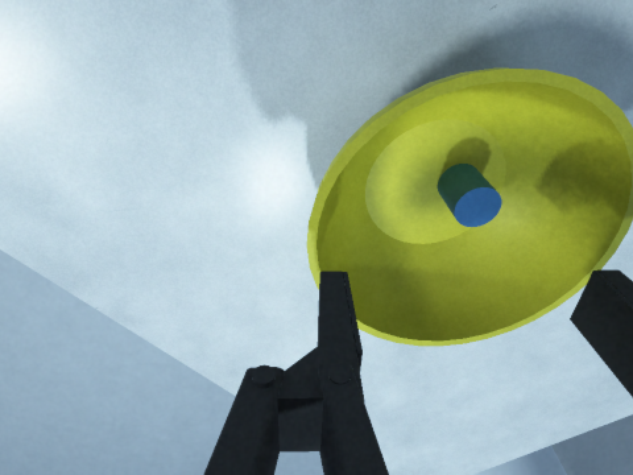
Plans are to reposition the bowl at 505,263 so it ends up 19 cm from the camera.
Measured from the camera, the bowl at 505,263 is 16.5 cm away.
